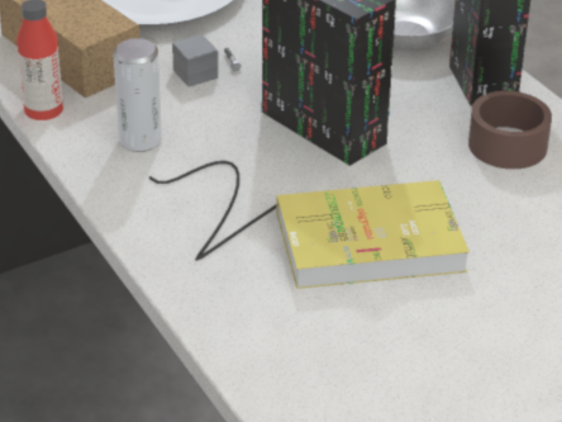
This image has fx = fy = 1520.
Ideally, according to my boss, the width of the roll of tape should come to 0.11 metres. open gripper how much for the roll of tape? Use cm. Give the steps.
Depth ≈ 178.7 cm
Edge pixels: (469, 125), (549, 134)
Apparent size = √((549 - 469)² + (134 - 125)²) = 81 px
Physical size = depth · apparent size / focal length = 178.7 · 81 / 1520 = 9.5 cm
